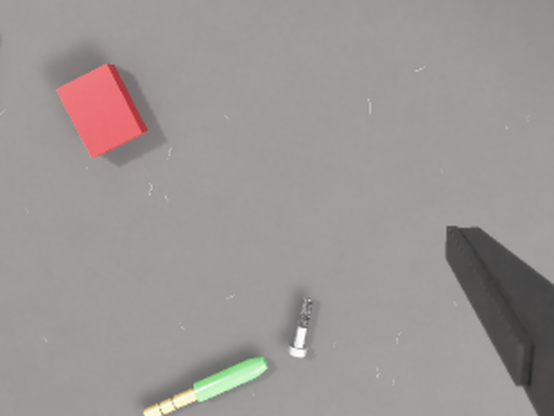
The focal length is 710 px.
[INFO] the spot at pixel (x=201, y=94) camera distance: 35.5cm
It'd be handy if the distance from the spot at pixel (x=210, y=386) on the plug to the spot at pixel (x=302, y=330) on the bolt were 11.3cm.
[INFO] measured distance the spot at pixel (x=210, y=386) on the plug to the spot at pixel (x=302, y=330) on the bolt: 5.5cm
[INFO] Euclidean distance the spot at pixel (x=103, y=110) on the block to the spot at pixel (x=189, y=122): 4.4cm
